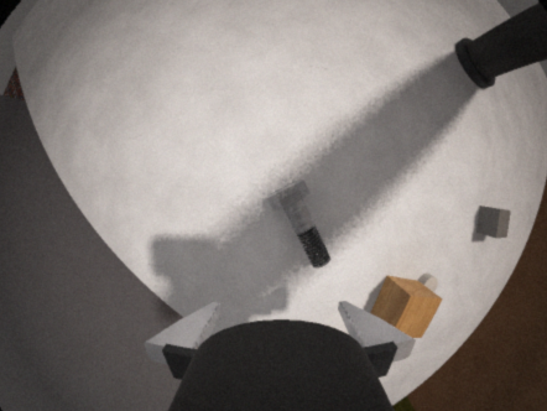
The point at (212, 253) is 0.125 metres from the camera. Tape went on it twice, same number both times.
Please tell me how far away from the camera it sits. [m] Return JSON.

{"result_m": 0.125}

